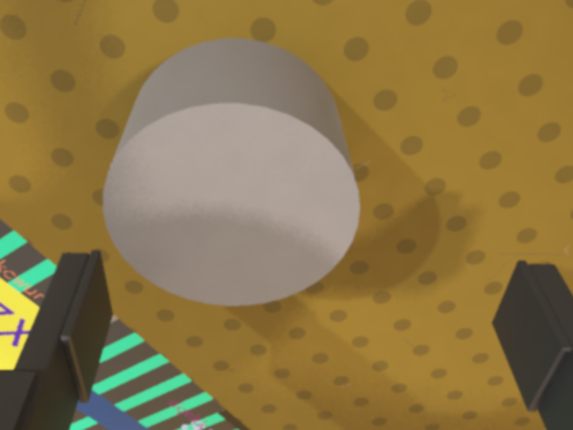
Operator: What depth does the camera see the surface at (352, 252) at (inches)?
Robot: 5.4 inches.
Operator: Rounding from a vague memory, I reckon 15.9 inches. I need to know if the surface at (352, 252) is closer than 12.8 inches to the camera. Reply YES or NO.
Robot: YES.
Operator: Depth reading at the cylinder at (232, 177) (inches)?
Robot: 3.5 inches.
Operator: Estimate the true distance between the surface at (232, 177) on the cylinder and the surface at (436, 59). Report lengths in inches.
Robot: 1.9 inches.
